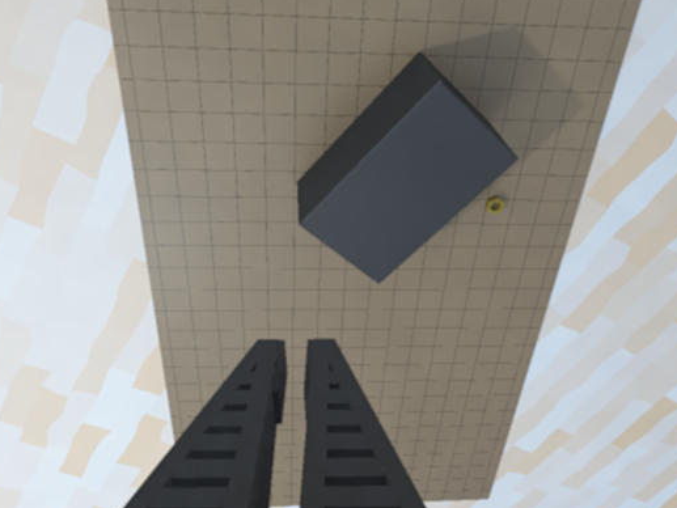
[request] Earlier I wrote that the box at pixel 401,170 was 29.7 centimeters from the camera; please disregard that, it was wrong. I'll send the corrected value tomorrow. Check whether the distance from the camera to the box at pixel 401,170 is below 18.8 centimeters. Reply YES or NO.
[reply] NO
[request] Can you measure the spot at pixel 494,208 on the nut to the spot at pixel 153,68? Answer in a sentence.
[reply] Measured point to point, the spot at pixel 494,208 on the nut and the spot at pixel 153,68 are 21.3 centimeters apart.
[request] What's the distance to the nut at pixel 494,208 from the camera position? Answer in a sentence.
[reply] The distance from the camera to the nut at pixel 494,208 is 37.5 centimeters.
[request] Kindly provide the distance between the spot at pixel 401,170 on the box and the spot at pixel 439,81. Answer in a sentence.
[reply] Measured point to point, the spot at pixel 401,170 on the box and the spot at pixel 439,81 are 4.6 centimeters apart.
